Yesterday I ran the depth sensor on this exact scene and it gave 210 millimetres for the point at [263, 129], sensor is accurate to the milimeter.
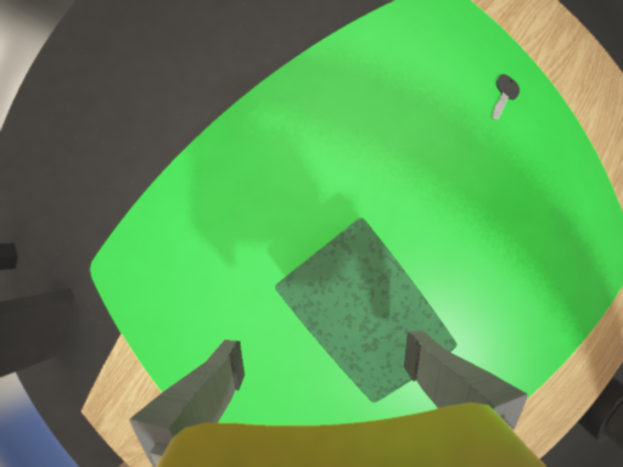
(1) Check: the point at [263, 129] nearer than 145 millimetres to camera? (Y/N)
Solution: N
